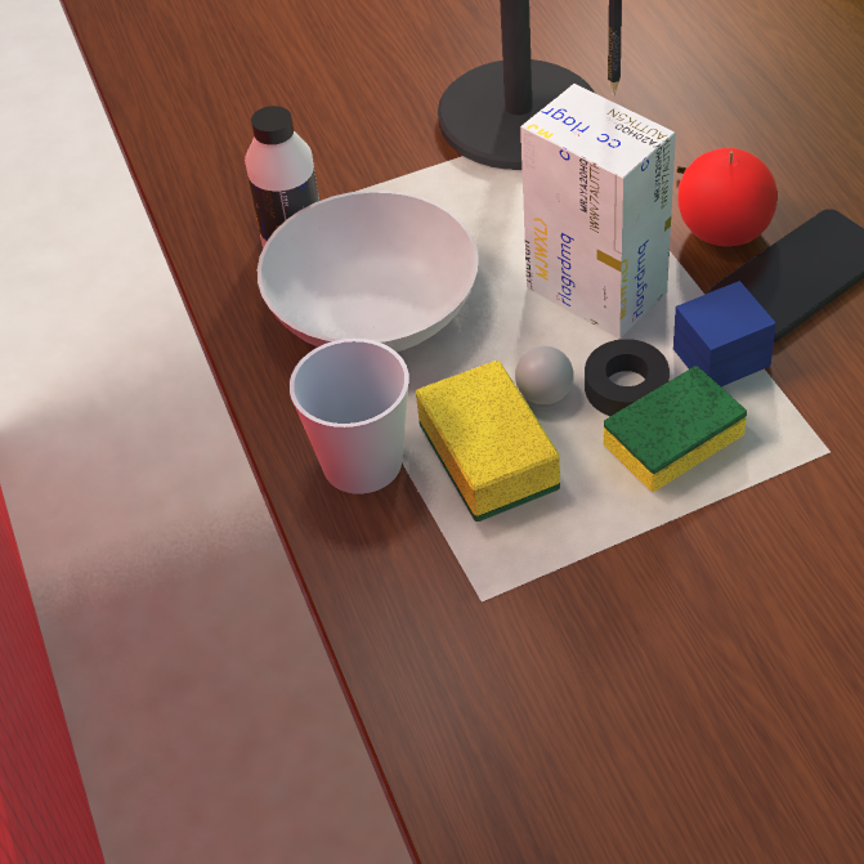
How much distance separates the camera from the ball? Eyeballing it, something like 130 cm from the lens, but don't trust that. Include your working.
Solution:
True size ≈ 4.1 cm
Edges: (515, 375), (572, 375)
Apparent size = 572 − 515 = 57 px
Focal length ≈ 1620 px
Depth = focal length × true size / apparent size = 1620 × 4.1 / 57 = 116.5 cm
